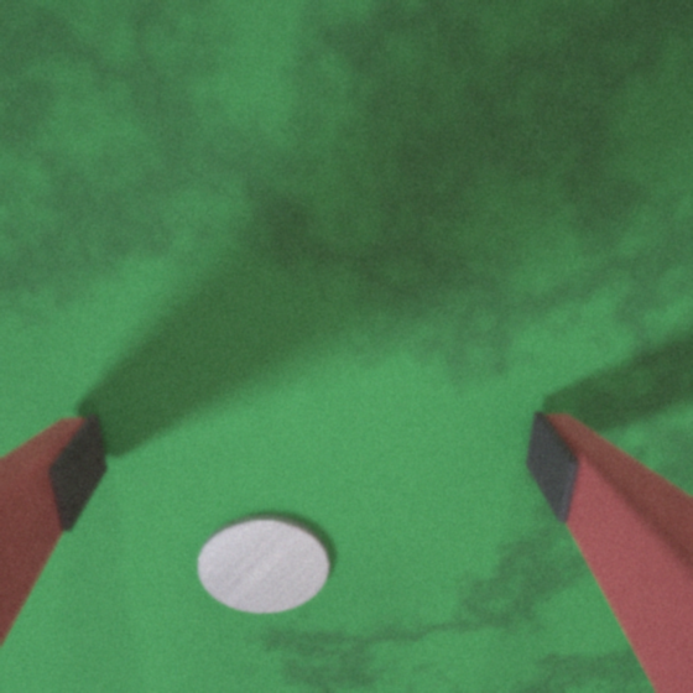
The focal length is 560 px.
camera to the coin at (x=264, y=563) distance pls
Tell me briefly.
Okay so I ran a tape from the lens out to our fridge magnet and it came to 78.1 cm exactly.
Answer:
The scene depth at the coin at (x=264, y=563) is 10.8 cm.
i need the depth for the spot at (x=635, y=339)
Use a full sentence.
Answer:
Relative to the camera, the spot at (x=635, y=339) sits at a depth of 9.2 cm.
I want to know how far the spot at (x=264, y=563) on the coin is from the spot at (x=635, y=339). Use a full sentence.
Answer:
The distance from the spot at (x=264, y=563) on the coin to the spot at (x=635, y=339) is 7.9 cm.
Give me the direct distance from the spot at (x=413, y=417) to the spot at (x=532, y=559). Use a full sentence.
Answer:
The 3D distance between the spot at (x=413, y=417) and the spot at (x=532, y=559) comes to 4.6 cm.
